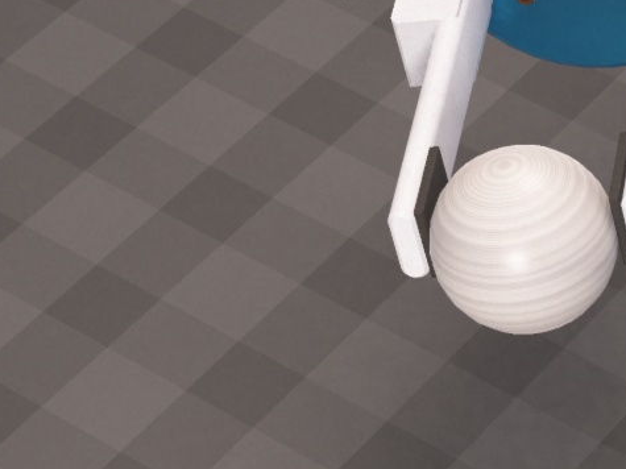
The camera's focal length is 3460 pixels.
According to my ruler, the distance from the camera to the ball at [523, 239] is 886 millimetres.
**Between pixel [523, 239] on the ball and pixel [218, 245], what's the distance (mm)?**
433 millimetres.

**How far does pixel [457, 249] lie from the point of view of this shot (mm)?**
894 millimetres.

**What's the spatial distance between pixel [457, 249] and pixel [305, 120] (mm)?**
470 millimetres.

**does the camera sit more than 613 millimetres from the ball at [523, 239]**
Yes.

